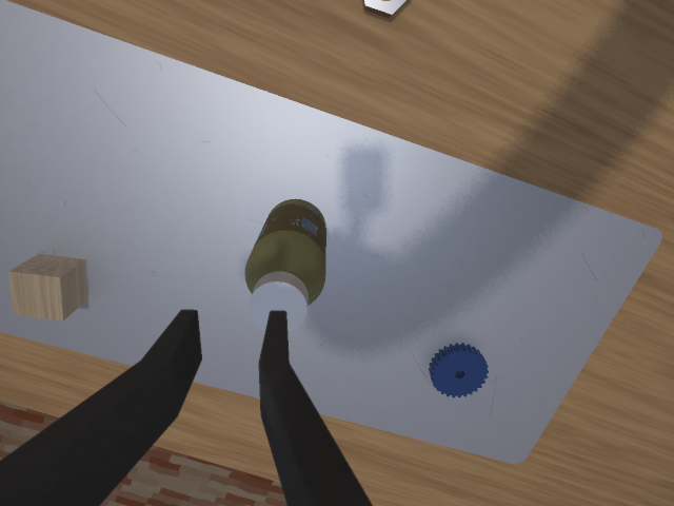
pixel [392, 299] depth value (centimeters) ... 38
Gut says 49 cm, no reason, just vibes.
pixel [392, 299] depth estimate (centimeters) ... 38
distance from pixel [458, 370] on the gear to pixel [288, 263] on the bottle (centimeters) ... 22
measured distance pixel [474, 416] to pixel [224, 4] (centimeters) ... 41
